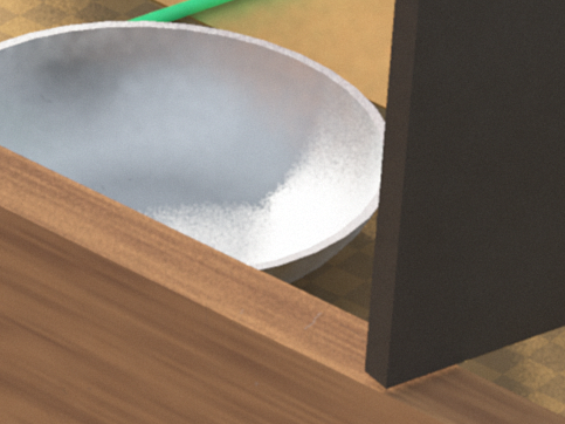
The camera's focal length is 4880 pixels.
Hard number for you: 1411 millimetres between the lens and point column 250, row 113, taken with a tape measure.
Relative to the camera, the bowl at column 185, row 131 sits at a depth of 1413 millimetres.
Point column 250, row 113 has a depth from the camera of 1411 millimetres.
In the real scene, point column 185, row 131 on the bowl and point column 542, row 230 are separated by 358 millimetres, point to point.
